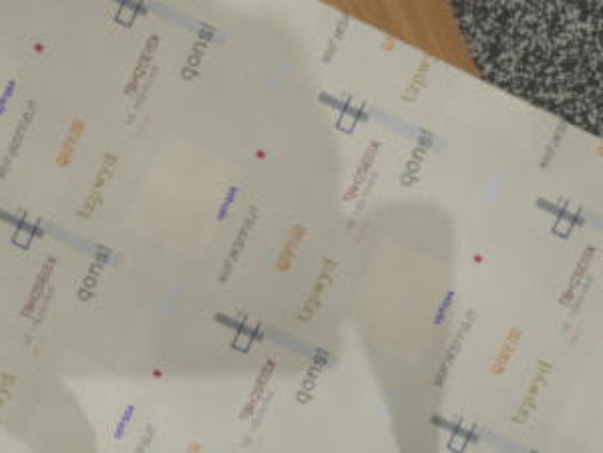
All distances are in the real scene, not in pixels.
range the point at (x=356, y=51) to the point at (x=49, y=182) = 9 centimetres.
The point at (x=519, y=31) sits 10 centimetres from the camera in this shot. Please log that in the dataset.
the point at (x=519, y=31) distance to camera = 10 centimetres.
